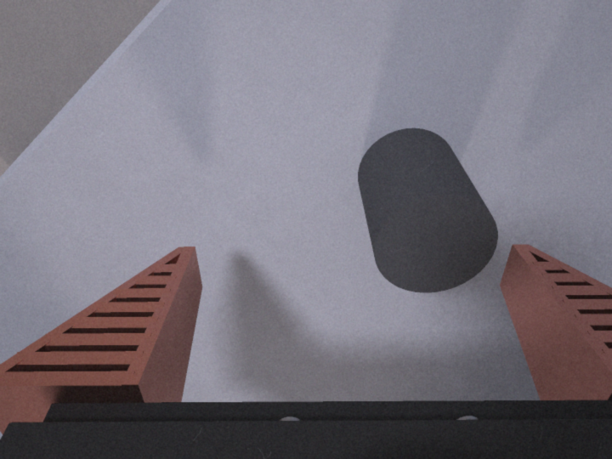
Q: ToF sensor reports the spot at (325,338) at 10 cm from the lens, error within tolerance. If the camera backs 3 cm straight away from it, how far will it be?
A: 13 cm
